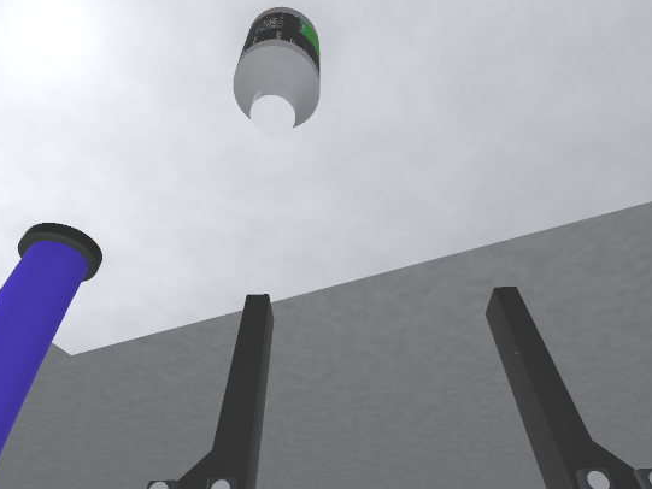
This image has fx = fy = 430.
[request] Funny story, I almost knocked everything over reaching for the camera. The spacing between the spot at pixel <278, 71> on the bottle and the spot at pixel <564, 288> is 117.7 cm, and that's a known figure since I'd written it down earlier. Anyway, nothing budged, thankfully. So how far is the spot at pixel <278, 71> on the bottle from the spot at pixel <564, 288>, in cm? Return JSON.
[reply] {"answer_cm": 117.7}
